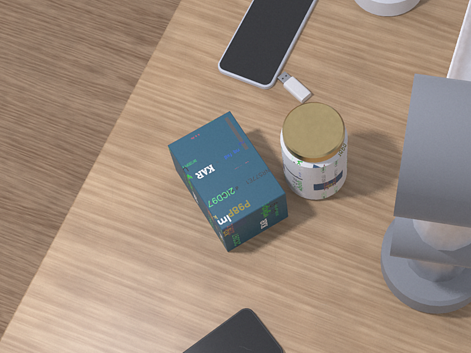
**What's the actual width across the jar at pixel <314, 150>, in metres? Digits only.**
0.068

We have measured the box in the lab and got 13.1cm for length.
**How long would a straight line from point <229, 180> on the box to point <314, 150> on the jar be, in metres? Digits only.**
0.101

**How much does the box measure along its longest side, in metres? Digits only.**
0.131

